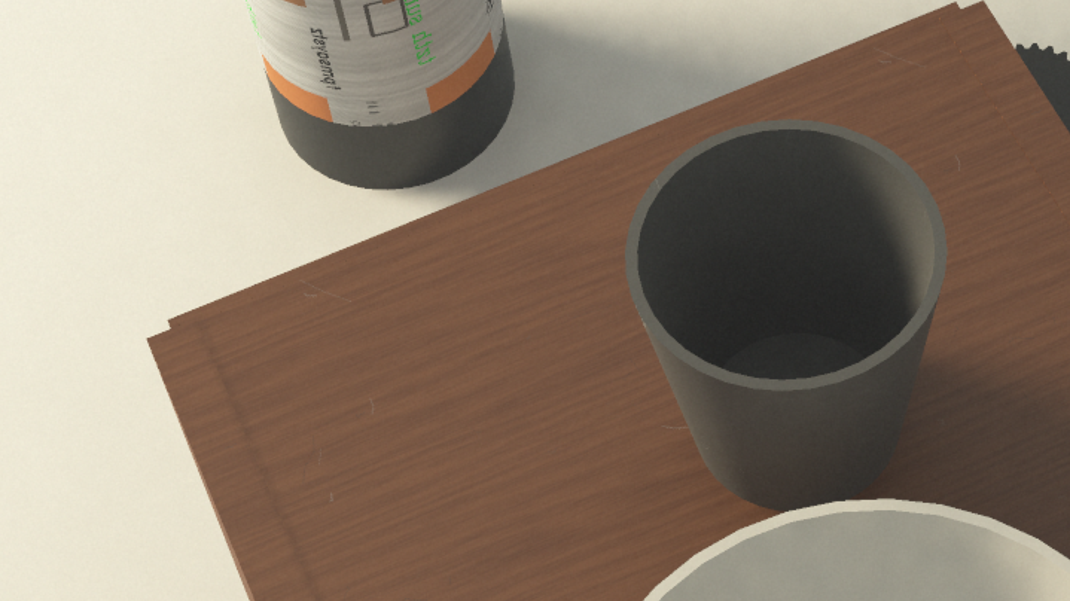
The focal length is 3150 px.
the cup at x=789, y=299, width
Around 3 inches.
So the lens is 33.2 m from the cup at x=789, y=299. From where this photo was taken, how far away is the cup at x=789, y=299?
I think there's been a mix-up: it looks like 33.2 inches, not 33.2 m.
